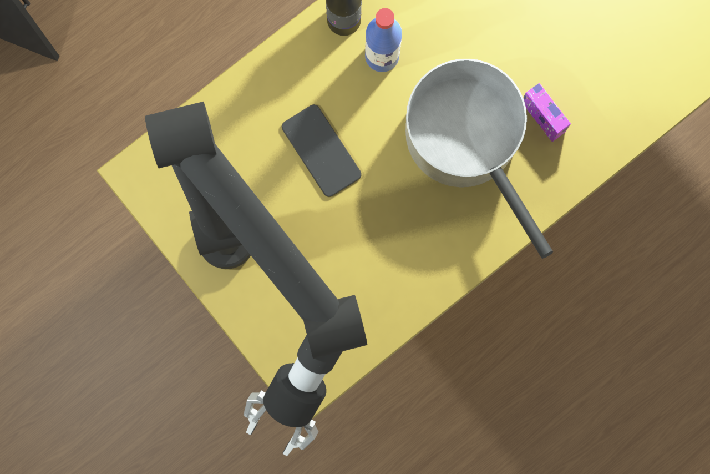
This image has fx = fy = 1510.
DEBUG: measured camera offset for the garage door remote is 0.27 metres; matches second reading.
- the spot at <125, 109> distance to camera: 3.55 metres
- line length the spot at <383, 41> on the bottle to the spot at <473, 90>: 0.23 metres
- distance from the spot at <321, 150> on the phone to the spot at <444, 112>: 0.22 metres
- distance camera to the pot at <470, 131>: 2.61 metres
